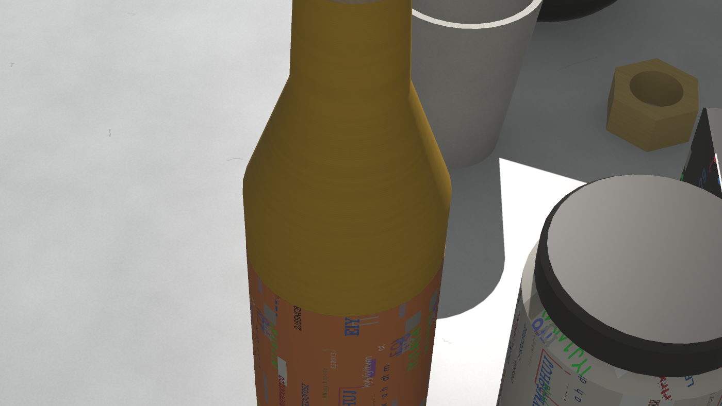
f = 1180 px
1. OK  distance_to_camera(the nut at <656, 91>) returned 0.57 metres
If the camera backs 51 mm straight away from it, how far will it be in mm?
621
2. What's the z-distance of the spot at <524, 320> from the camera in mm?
356
